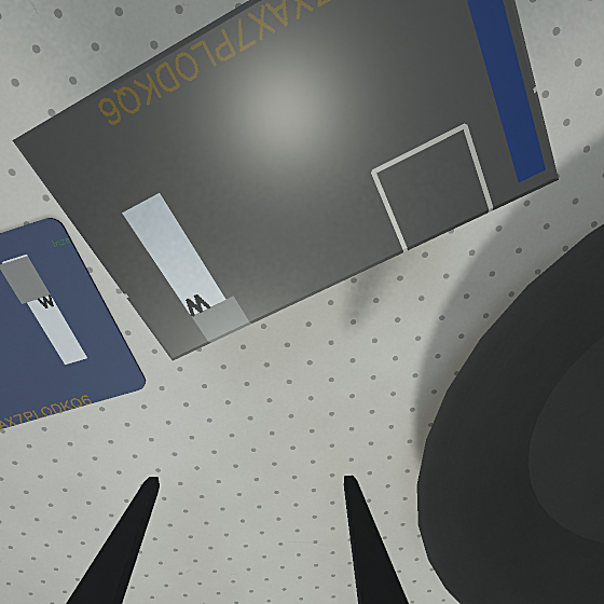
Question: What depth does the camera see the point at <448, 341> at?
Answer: 13 cm

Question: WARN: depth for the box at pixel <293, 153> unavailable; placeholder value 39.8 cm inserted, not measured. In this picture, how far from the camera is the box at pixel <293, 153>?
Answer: 6 cm

